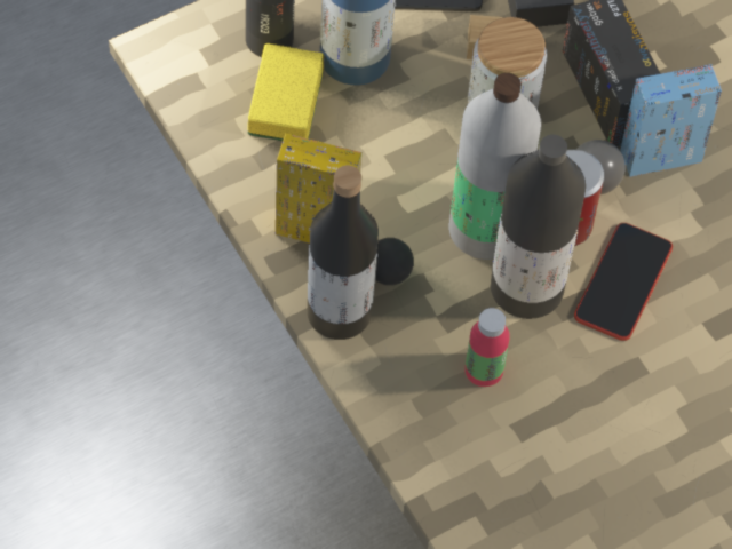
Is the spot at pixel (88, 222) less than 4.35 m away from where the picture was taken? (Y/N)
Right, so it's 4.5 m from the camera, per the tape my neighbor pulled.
N
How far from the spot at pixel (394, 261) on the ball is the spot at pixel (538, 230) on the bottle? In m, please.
It comes to 0.24 m.
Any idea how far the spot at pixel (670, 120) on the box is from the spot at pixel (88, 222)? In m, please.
Straight line: 1.29 m.
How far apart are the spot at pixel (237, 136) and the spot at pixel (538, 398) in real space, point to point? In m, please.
Straight line: 0.55 m.
